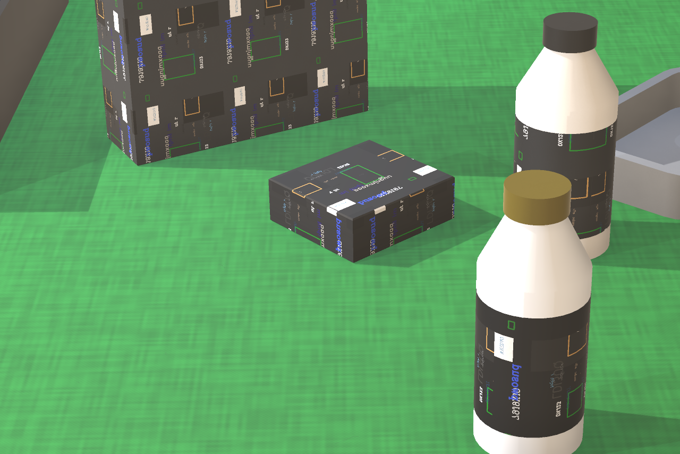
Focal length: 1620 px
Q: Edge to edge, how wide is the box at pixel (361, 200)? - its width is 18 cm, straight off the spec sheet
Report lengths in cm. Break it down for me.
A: Actual size ≈ 18.0 cm, as given
No estimate is needed, so the answer is 18.0 cm.
